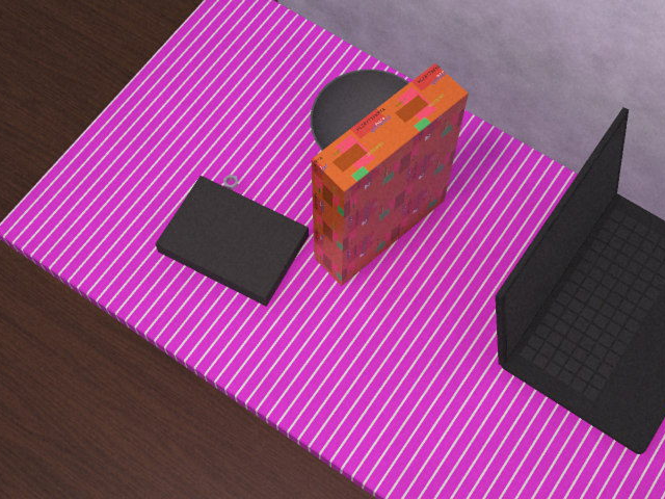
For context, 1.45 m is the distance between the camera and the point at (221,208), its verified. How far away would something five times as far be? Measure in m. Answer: 7.25 m.
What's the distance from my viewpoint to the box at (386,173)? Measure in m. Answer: About 1.23 m.
